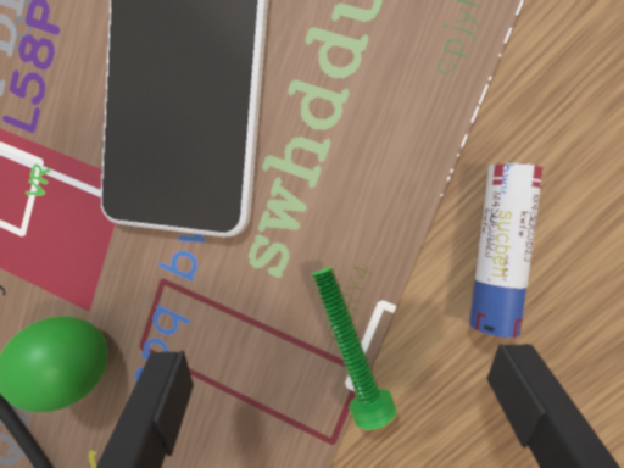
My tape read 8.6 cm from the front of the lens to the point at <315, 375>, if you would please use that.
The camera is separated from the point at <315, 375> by 8.6 cm.
